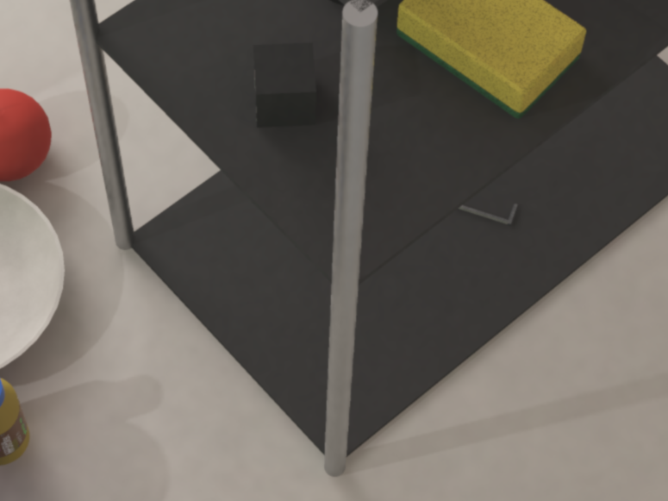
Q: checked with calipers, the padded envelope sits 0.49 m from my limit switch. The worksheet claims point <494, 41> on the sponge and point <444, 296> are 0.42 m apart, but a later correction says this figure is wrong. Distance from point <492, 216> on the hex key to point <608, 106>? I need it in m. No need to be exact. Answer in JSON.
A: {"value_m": 0.15}
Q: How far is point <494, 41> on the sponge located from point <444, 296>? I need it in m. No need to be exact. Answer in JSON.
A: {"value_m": 0.31}
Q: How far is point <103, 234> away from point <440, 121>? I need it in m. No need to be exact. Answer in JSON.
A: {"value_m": 0.38}
